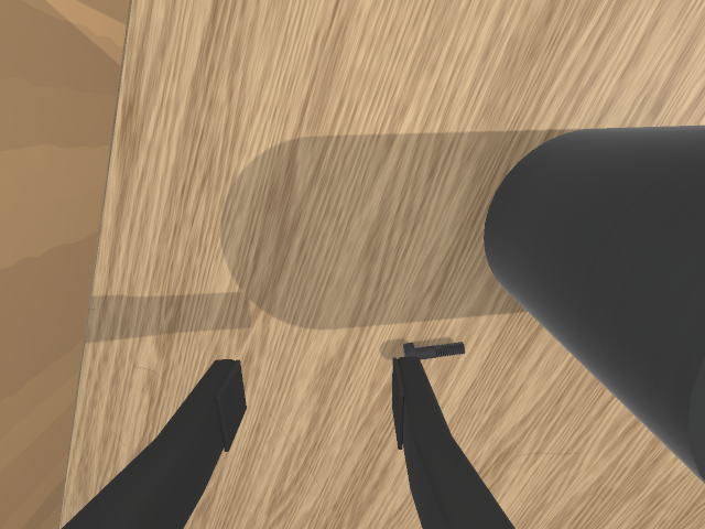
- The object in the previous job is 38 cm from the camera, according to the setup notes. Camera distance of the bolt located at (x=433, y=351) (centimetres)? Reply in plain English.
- The distance from the camera to the bolt located at (x=433, y=351) is 17 cm.
